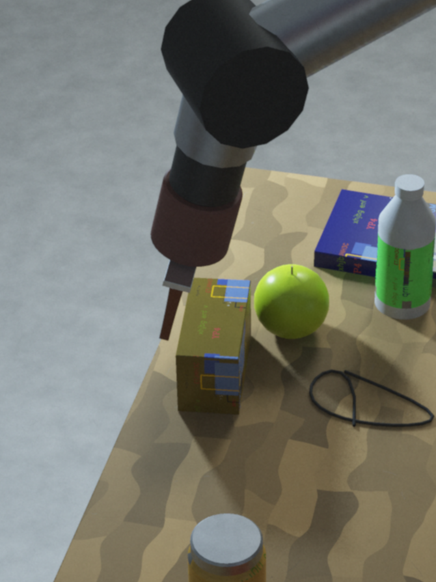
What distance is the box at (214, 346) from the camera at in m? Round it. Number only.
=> 1.7
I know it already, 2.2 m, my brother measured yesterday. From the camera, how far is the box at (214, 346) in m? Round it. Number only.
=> 2.2
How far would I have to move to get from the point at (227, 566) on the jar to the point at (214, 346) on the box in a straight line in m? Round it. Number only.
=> 0.5
